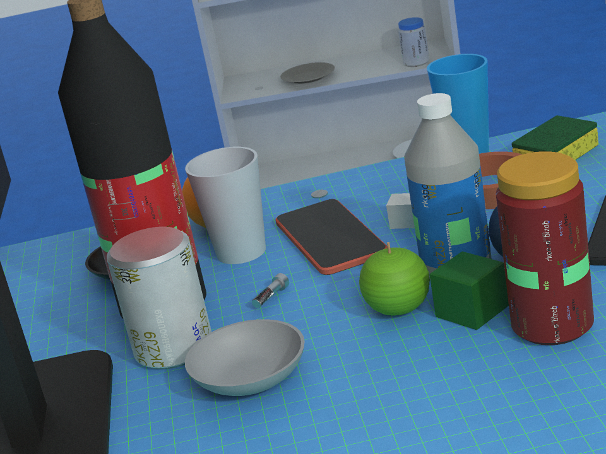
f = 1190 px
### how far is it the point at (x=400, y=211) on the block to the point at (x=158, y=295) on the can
12.1in.

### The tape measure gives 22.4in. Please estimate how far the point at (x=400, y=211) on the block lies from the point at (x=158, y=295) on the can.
22.4in.

